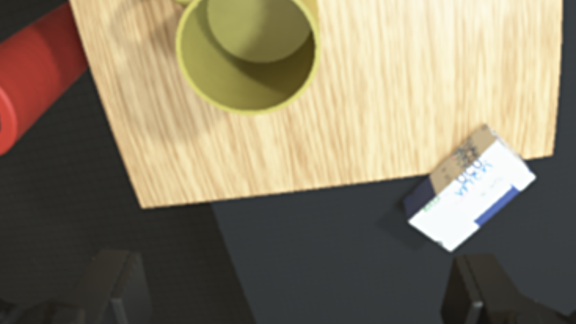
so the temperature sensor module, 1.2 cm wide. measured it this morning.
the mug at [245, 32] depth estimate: 37.5 cm
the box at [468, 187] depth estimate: 40.8 cm
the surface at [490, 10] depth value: 36 cm
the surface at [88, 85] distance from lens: 122.3 cm
